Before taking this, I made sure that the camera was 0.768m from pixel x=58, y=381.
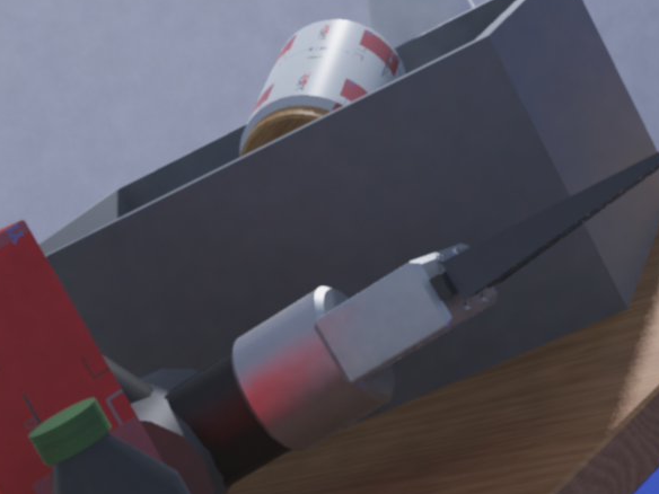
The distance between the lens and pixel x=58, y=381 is 0.768m.
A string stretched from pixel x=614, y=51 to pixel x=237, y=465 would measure 4.088m.
